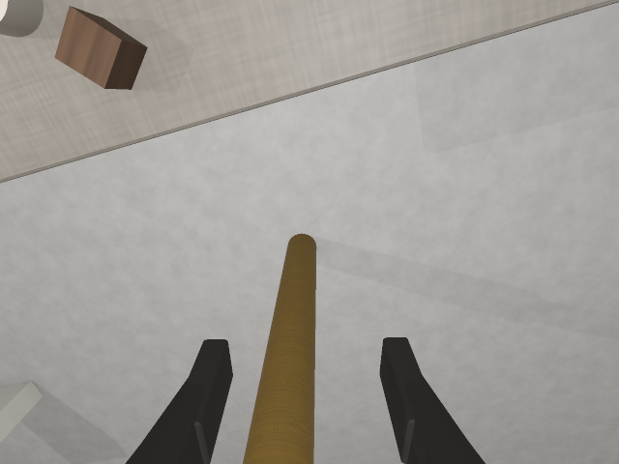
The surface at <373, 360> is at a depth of 1165 mm.
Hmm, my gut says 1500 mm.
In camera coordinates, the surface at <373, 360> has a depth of 1165 mm.
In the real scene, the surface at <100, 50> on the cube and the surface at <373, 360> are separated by 1195 mm, point to point.
